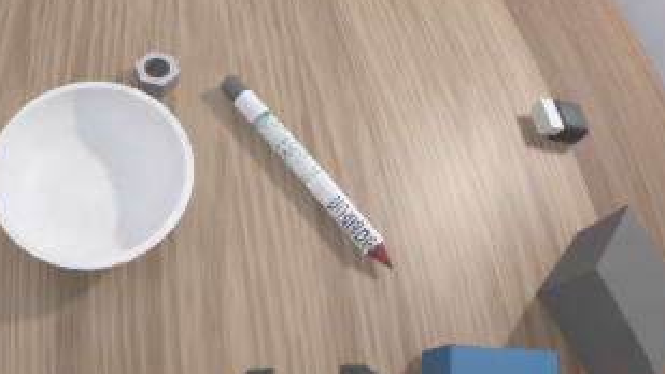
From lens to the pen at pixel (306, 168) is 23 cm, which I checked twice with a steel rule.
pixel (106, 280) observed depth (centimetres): 18.1
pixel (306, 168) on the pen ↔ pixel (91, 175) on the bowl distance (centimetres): 10.2
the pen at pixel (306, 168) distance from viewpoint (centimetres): 23
